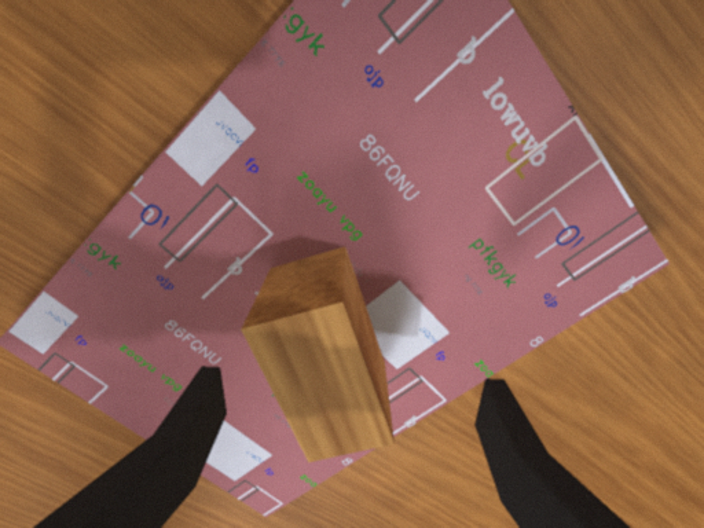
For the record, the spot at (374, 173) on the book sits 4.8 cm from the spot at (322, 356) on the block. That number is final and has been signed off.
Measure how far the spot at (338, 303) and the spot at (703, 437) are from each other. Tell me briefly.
I get 17.2 cm.
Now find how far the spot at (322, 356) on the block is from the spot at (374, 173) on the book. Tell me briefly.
4.8 cm, as you mentioned.
